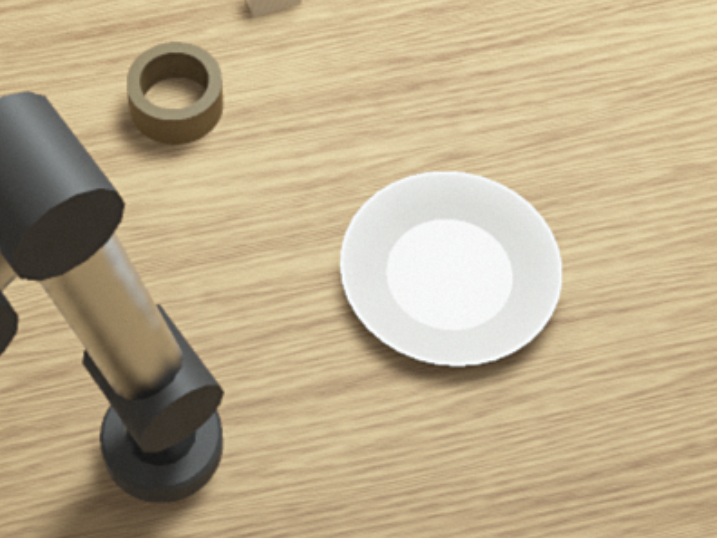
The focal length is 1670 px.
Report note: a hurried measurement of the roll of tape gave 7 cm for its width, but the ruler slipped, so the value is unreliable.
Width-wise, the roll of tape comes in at 10 cm.
